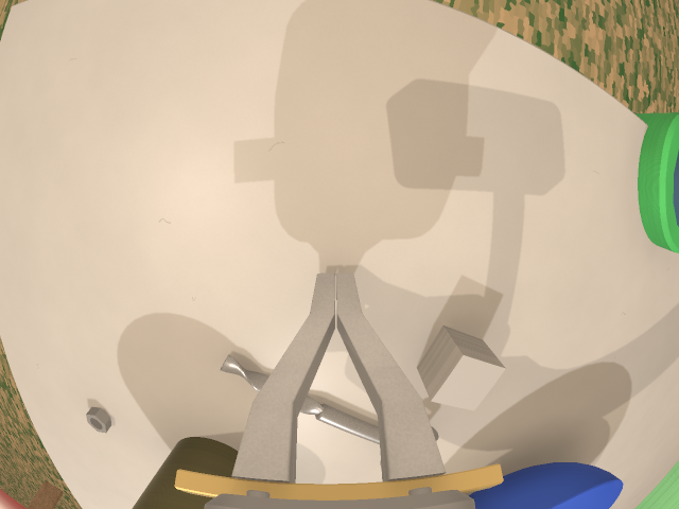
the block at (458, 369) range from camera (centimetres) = 12
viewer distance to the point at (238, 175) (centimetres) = 12
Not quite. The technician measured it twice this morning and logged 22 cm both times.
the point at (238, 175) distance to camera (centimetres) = 22
